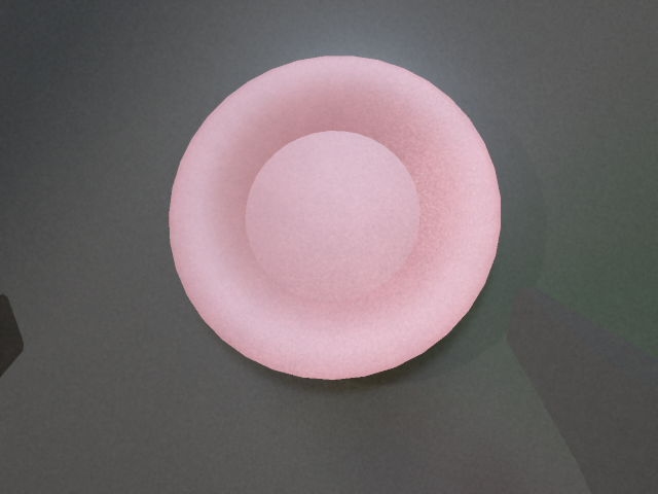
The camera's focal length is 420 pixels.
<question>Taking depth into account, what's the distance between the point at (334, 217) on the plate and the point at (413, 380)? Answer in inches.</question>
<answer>3.1 in</answer>
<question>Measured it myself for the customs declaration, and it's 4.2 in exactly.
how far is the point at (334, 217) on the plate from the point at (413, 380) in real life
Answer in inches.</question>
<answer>4.2 in</answer>
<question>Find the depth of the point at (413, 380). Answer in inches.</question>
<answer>9.5 in</answer>
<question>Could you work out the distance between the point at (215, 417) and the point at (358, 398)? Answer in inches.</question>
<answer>3.4 in</answer>
